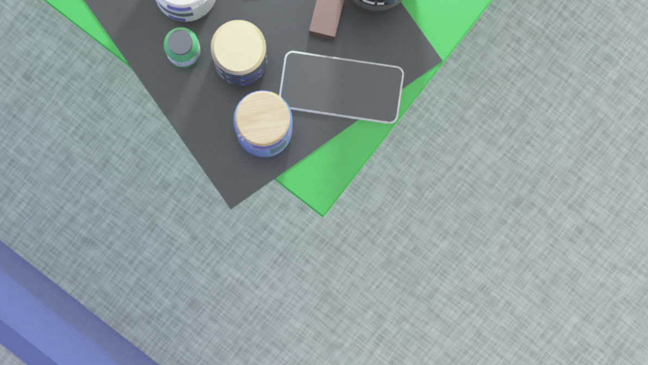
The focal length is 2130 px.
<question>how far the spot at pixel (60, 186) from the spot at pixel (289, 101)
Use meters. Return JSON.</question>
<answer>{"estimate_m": 0.86}</answer>
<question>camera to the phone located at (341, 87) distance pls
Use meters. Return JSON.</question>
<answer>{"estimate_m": 2.65}</answer>
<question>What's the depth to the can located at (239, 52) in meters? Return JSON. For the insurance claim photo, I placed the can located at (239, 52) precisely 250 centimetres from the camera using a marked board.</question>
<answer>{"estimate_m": 2.5}</answer>
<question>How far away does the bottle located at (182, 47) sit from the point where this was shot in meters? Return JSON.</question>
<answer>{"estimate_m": 2.53}</answer>
